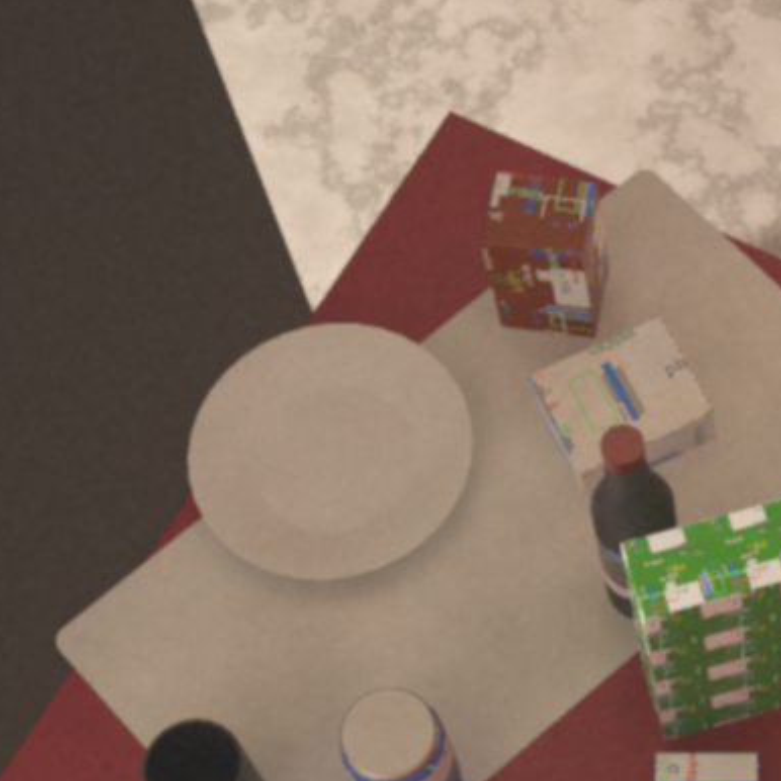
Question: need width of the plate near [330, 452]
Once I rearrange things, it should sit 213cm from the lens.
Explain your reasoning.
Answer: Depth ≈ 183.5 cm
Endpoints: (189, 451), (470, 451)
Size in the image = 470 - 189 = 281 px
Focal length ≈ 2380 px
Real size = depth · size in the image / focal length = 183.5 · 281 / 2380 = 21.7 cm
